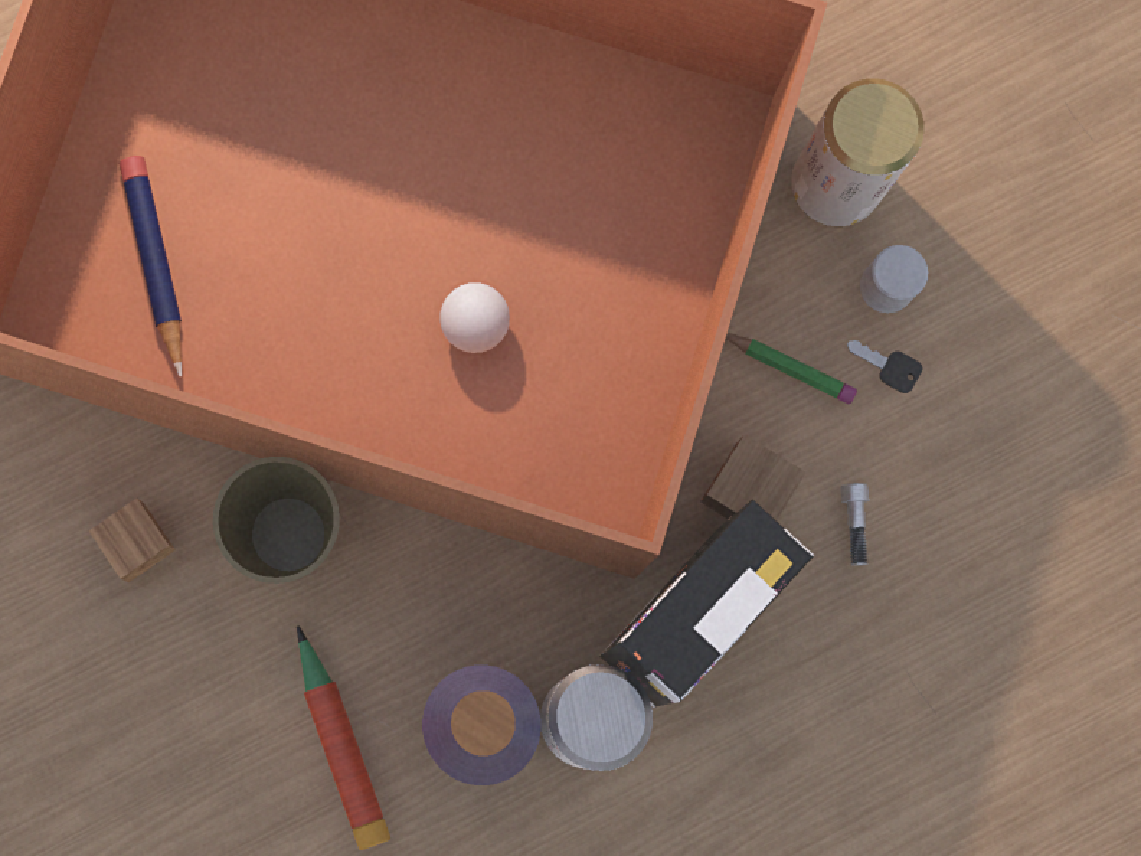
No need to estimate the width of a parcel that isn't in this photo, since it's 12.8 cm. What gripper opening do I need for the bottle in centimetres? ~5.8 cm
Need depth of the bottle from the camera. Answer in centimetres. ~109.8 cm
